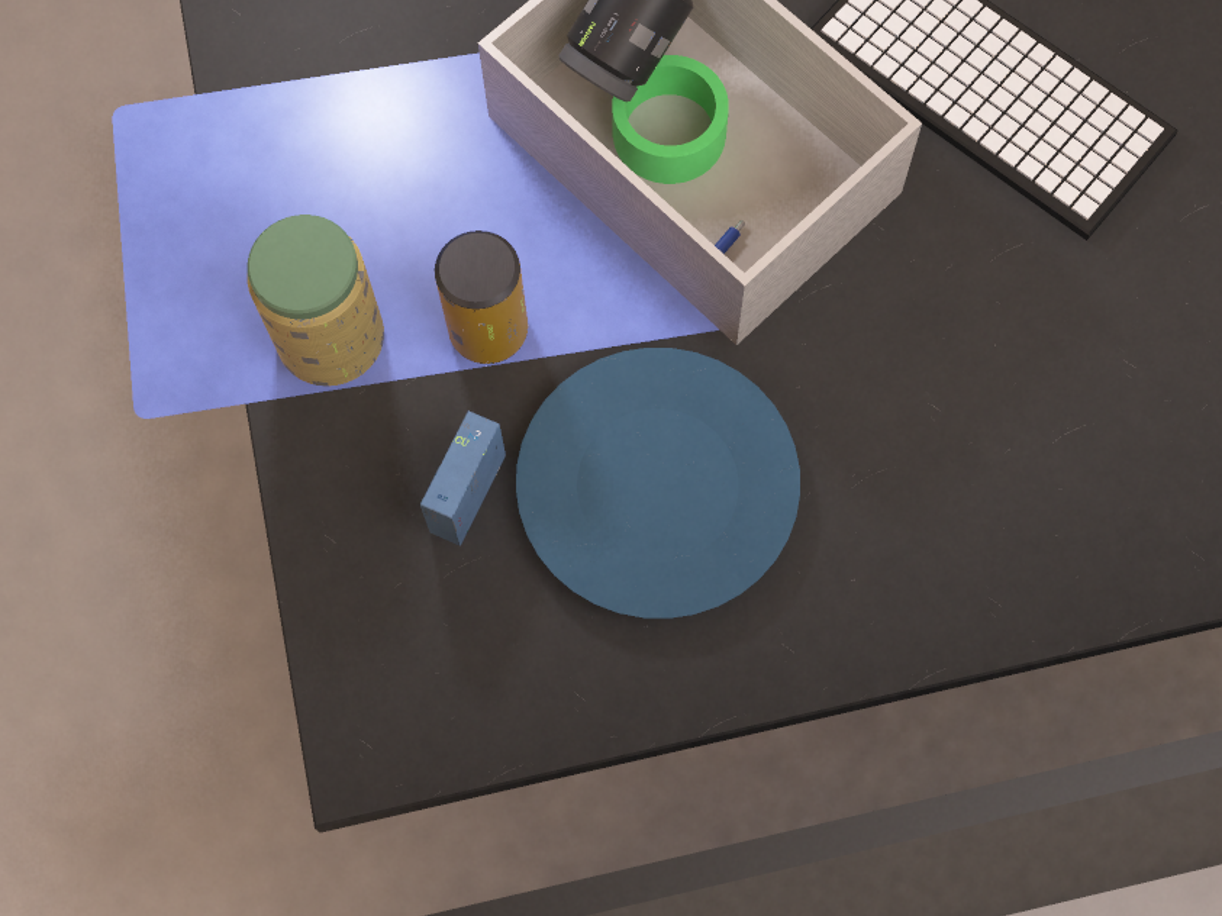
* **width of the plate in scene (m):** 0.22
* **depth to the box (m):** 1.41
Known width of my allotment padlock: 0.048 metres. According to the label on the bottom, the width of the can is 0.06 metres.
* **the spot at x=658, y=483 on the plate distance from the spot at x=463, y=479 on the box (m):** 0.16
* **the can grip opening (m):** 0.06
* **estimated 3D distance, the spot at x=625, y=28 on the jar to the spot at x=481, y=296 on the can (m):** 0.25
